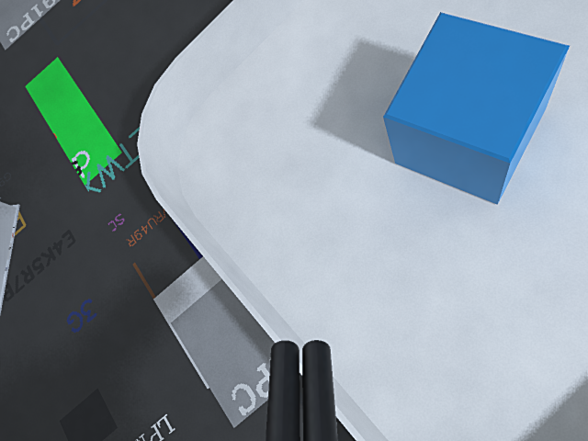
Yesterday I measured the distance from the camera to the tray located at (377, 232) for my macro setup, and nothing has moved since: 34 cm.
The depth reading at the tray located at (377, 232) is 34 cm.
